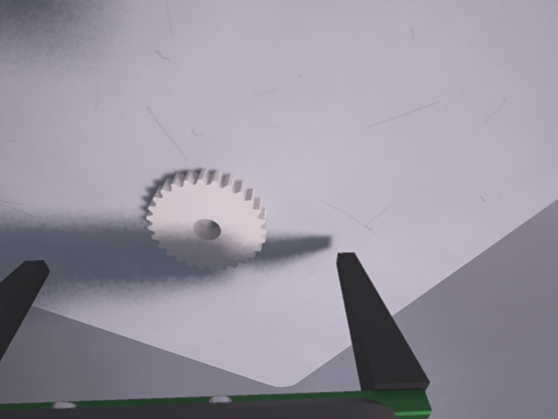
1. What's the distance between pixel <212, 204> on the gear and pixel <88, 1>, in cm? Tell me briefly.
I get 6.6 centimeters.
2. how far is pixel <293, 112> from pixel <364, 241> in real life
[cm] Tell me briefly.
Somewhere around 6.1 centimeters.
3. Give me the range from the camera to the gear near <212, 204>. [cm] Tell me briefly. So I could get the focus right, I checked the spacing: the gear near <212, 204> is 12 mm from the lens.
About 12 centimeters, going by the photo. Is 12 mm a typo?
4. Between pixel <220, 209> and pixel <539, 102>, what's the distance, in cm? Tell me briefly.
Straight line: 10.5 centimeters.
